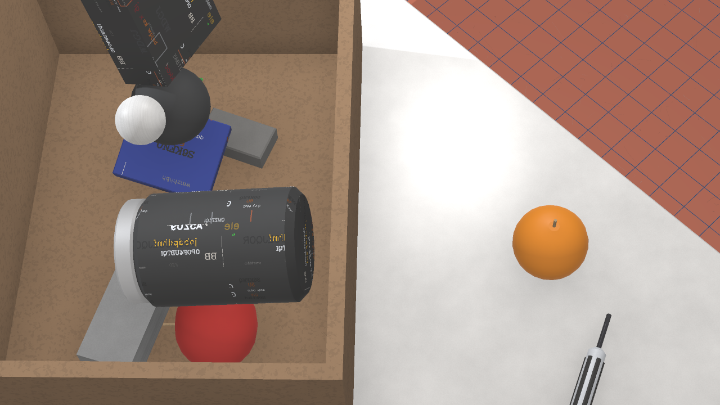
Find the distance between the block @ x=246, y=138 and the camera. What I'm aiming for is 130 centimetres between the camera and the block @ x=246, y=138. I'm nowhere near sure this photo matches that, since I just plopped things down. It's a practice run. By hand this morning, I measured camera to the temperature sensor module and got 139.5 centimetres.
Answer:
~107.2 centimetres.
